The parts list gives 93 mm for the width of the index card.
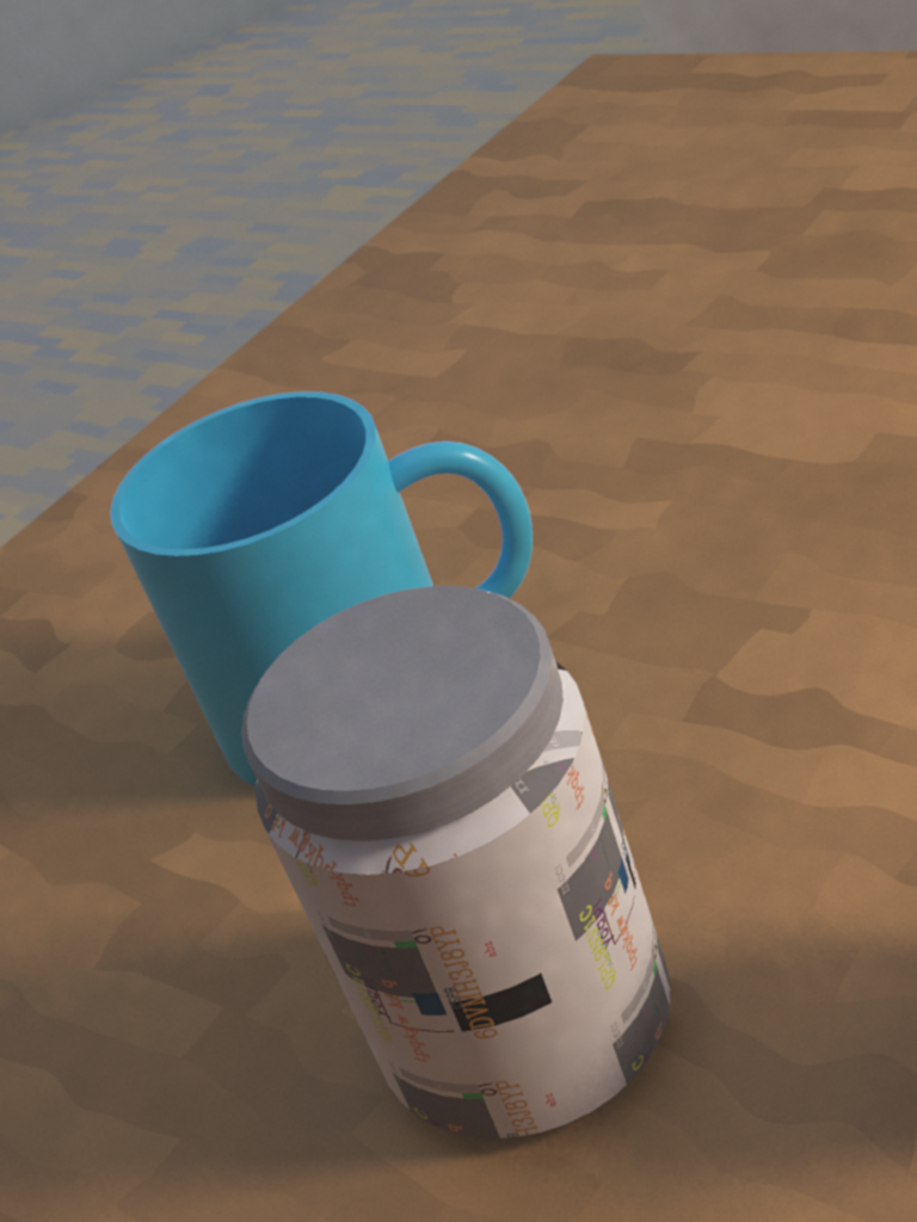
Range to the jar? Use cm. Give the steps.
Physical size ≈ 7.6 cm
Edges: (307, 915), (617, 811)
Apparent size = √((617 - 307)² + (915 - 811)²) = 327 px
Focal length ≈ 1790 px
Depth = focal length × physical size / apparent size = 1790 × 7.6 / 327 = 41.6 cm
